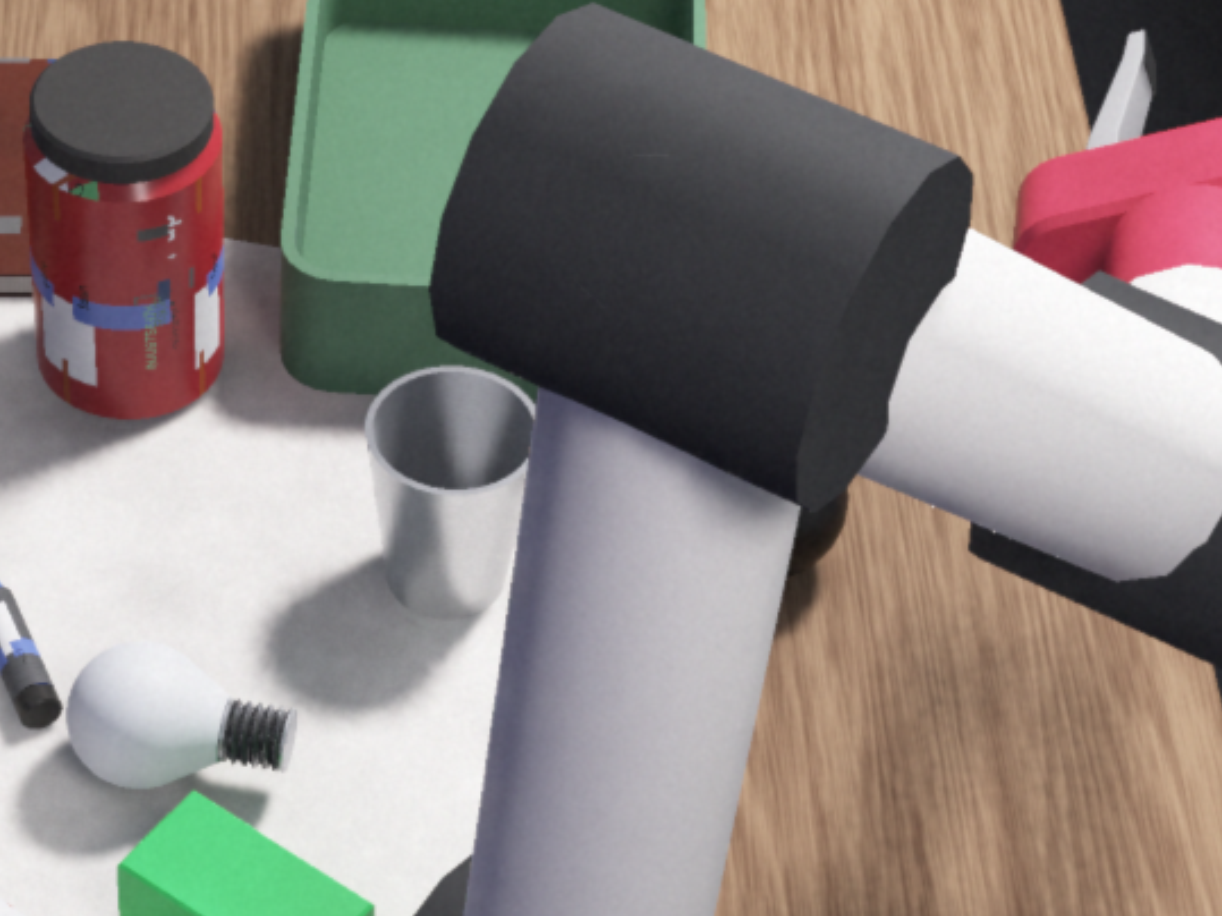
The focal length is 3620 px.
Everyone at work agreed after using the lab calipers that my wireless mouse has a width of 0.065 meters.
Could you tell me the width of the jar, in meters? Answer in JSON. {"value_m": 0.08}
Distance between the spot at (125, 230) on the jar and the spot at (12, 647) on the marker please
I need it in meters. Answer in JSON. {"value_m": 0.17}
